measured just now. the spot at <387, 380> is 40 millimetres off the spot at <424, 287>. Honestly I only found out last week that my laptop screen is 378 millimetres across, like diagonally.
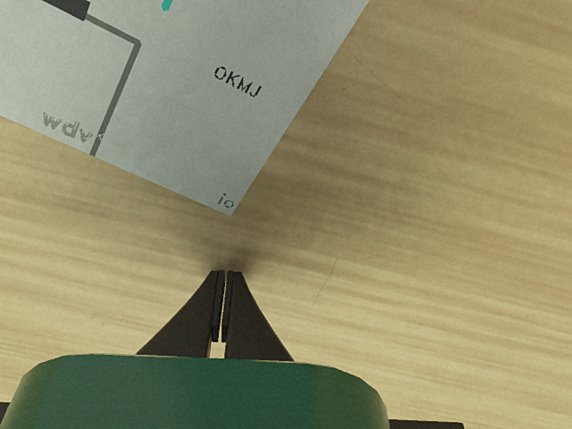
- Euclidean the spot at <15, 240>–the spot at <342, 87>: 89 millimetres
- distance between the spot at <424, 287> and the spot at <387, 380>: 40 millimetres
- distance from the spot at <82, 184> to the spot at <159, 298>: 39 millimetres
